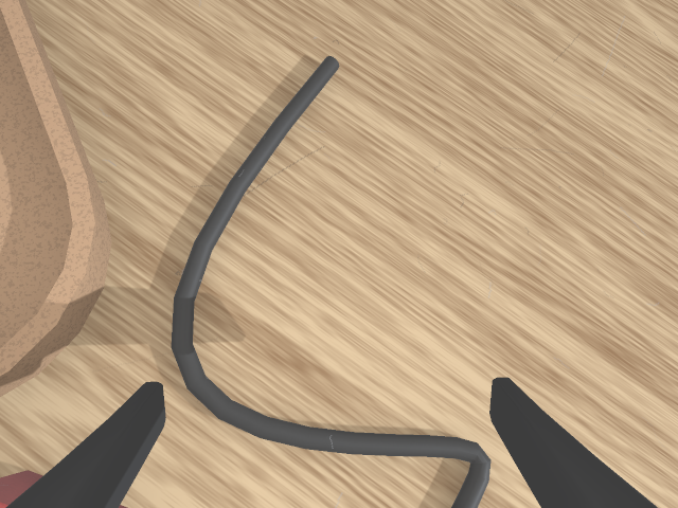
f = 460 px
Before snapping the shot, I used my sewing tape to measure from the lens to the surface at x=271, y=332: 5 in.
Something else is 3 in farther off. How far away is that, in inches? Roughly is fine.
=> 8 in
